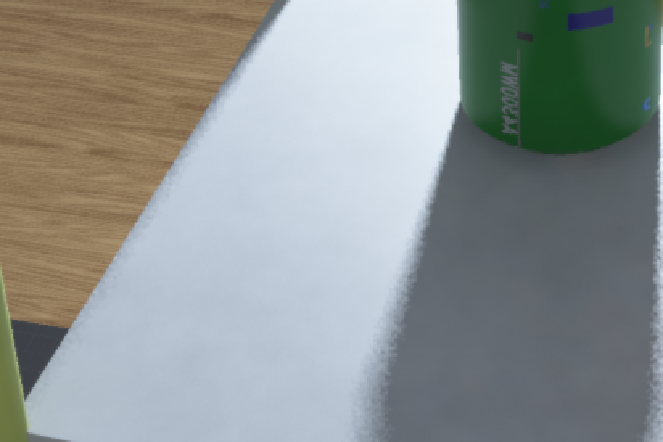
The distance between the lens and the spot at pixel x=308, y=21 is 118 centimetres.
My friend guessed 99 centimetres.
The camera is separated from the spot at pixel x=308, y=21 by 118 centimetres.
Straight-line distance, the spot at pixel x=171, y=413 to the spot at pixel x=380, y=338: 9 centimetres.
